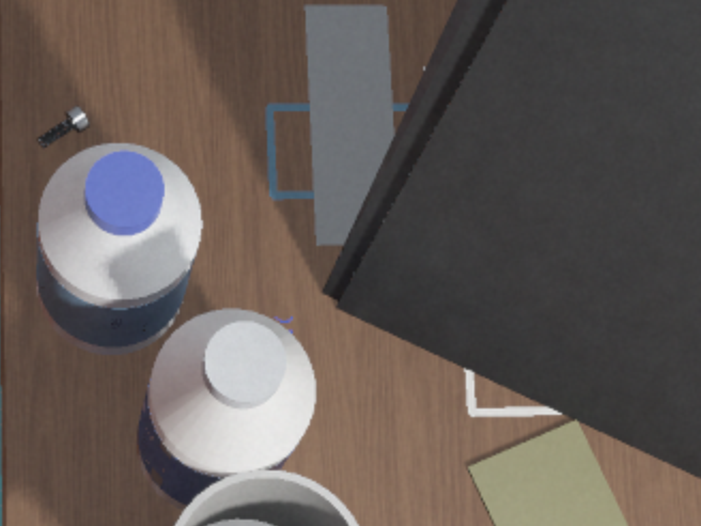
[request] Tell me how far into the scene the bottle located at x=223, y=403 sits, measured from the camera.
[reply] 80.1 centimeters.
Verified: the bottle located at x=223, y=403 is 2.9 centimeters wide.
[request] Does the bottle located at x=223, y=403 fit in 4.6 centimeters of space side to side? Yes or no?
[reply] Yes.
